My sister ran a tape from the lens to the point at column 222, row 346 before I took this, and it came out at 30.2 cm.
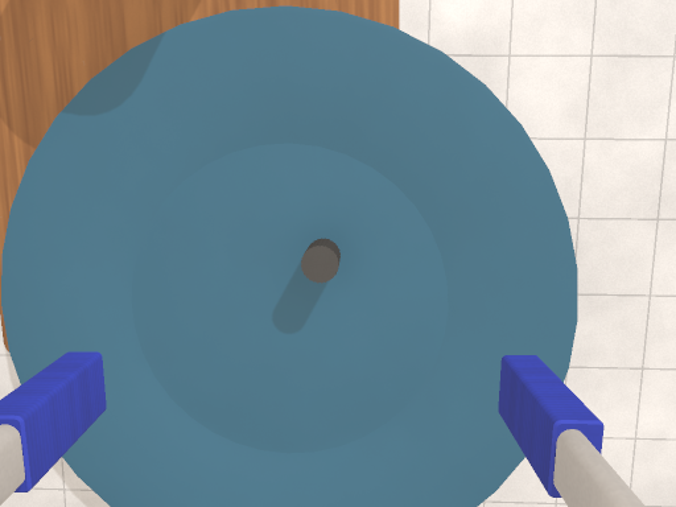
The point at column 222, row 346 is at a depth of 30.2 cm.
